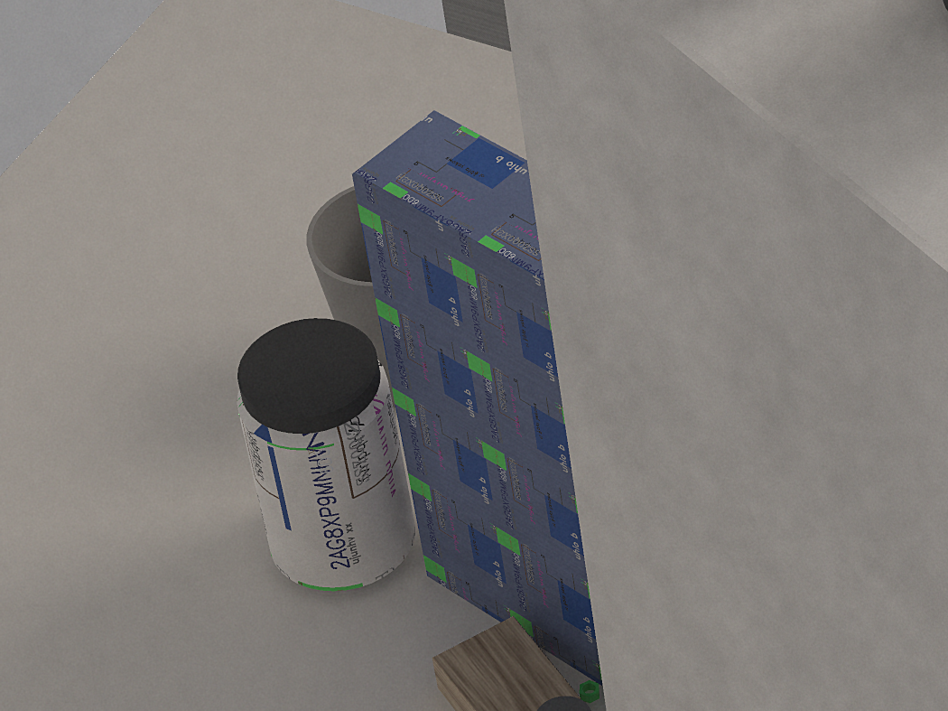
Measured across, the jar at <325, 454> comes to 0.07 meters.
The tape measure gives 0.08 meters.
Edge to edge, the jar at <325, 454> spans 0.08 meters.
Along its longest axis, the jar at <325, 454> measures 0.15 meters.
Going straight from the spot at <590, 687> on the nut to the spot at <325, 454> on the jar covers 0.19 meters.
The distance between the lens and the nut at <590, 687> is 2.07 meters.
